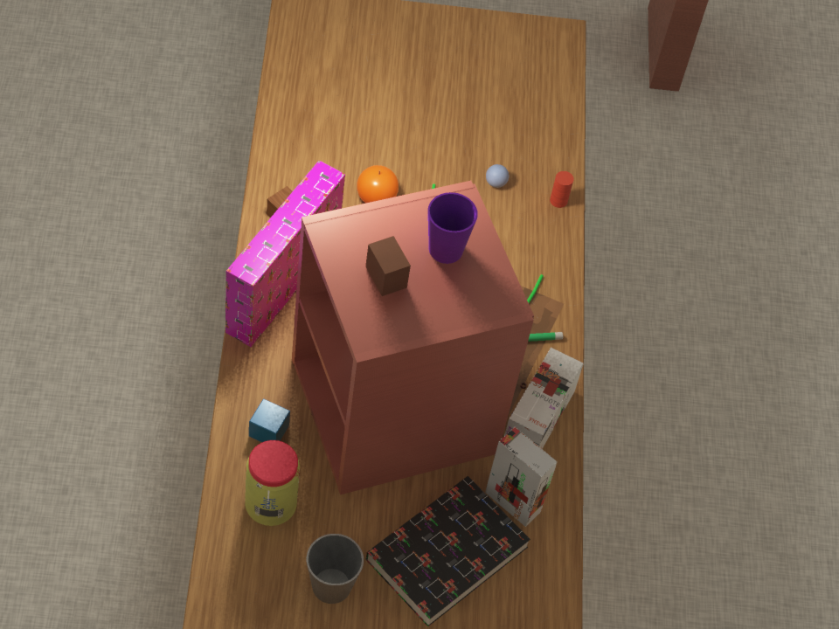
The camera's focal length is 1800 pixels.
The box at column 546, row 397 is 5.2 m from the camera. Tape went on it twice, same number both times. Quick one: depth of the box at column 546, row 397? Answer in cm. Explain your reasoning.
Depth = 520.0 cm (from the question)
So the depth is 520.0 cm.
